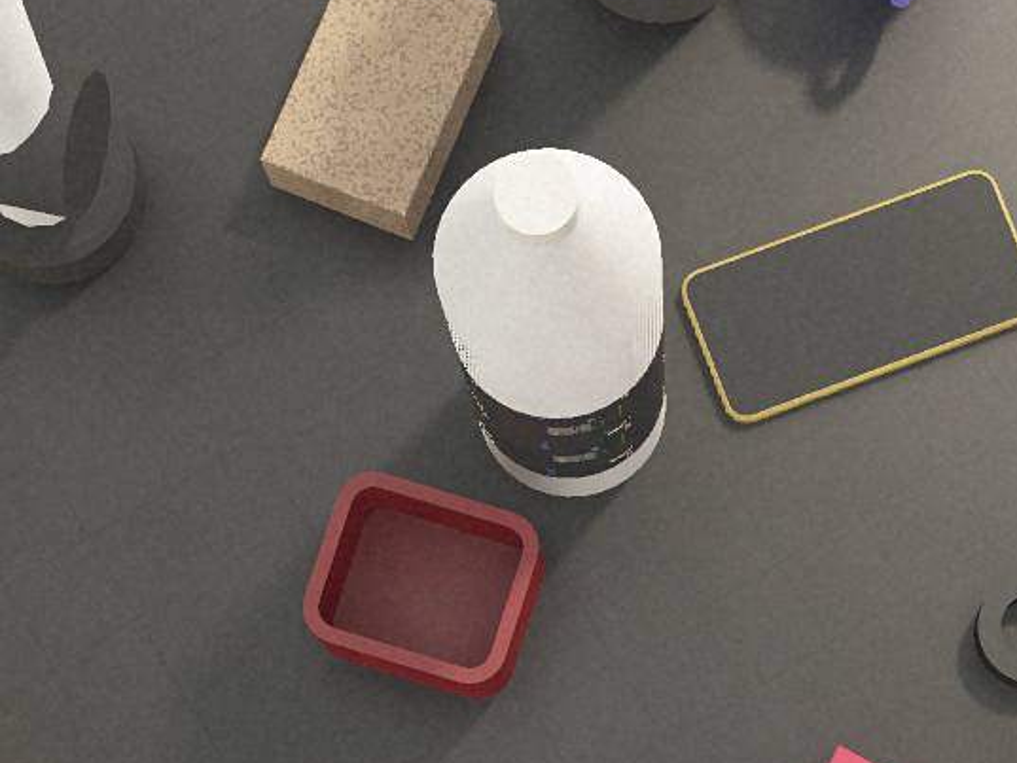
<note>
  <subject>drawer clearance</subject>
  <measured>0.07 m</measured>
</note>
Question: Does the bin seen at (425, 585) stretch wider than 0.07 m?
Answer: Yes

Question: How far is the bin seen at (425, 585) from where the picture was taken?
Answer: 1.25 m, roughly.

